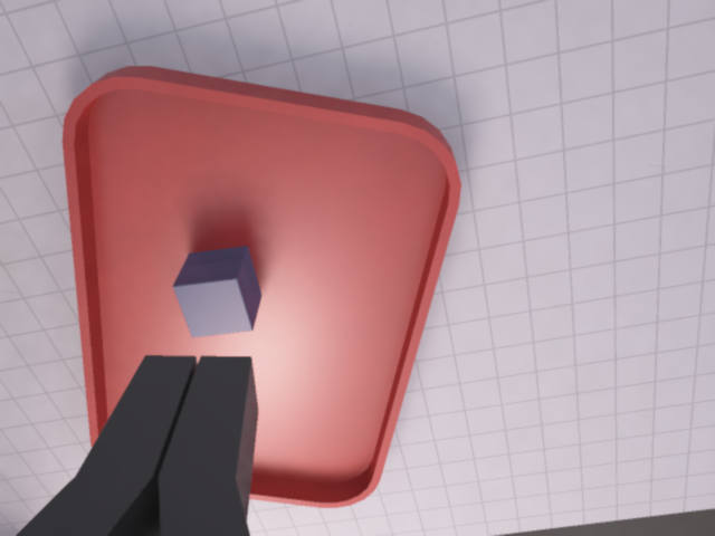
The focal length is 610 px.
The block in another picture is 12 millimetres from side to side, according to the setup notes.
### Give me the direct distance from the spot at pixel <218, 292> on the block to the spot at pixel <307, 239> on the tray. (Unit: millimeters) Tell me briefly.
Around 56 millimetres, point to point.

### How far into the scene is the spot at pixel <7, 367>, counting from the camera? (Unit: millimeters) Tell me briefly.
It's 390 millimetres away.

